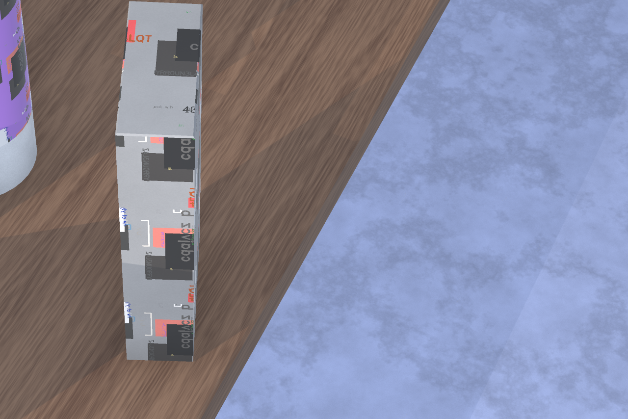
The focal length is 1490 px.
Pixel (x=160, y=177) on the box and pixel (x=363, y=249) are 138.4cm apart.
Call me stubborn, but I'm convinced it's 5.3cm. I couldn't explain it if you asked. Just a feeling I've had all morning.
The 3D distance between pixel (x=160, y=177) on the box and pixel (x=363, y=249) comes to 138.4cm.
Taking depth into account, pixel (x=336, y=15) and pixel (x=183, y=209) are 32.7cm apart.
